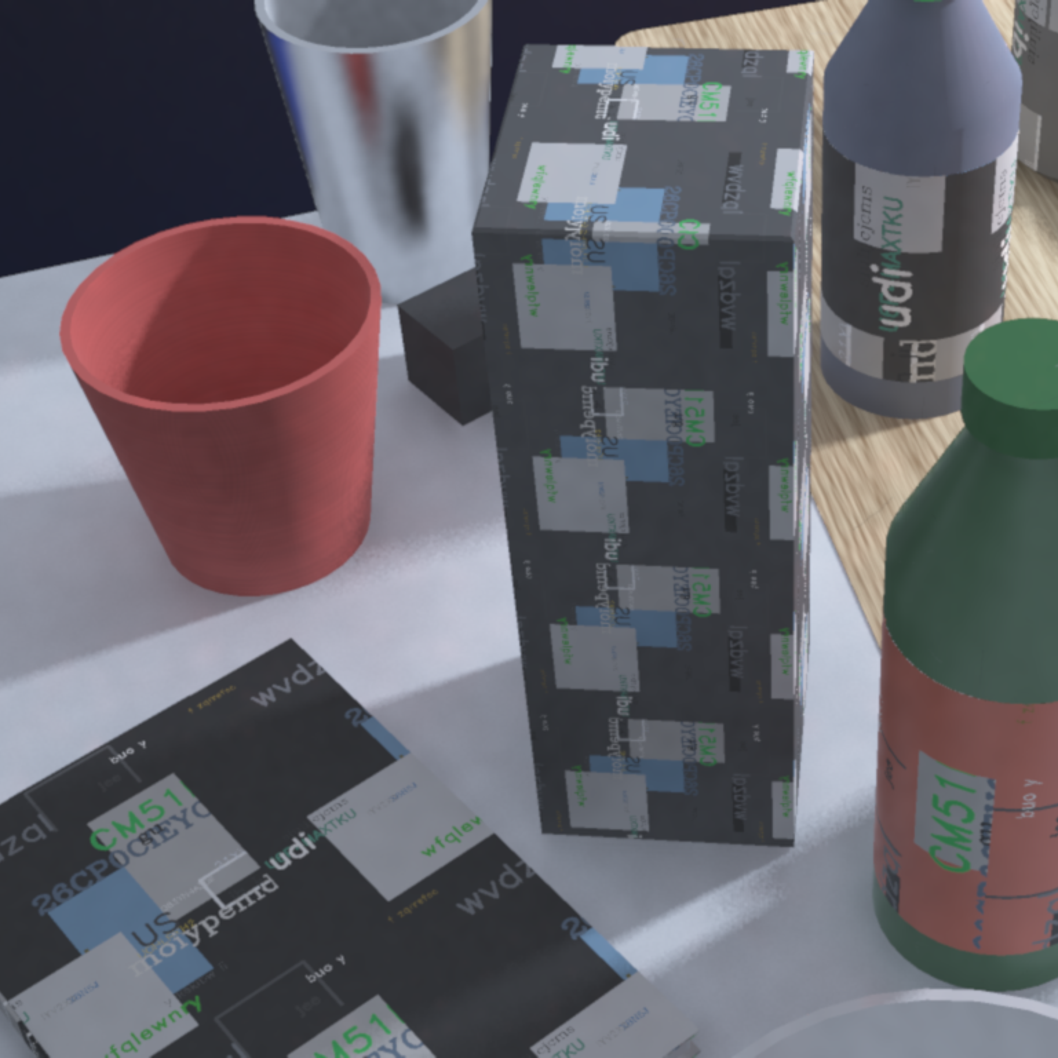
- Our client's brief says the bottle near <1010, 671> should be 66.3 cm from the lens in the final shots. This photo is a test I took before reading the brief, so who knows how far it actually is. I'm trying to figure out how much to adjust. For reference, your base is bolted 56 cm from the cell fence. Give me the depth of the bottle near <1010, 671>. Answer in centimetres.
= 47.6
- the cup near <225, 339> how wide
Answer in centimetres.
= 8.1
